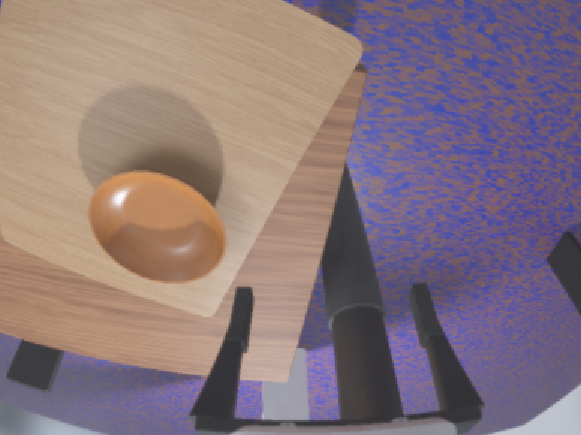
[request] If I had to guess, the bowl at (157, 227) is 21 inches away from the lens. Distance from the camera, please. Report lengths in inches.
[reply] The bowl at (157, 227) sits about 16.1 inches away.
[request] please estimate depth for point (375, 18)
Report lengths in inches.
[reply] It's about 35.6 inches away.
